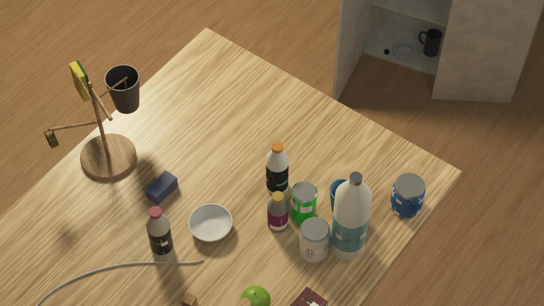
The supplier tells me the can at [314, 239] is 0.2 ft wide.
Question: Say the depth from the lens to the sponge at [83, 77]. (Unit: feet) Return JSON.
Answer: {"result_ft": 6.7}

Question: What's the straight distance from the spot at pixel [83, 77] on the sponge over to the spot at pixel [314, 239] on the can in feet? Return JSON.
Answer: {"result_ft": 2.1}

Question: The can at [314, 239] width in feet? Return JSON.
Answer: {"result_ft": 0.2}

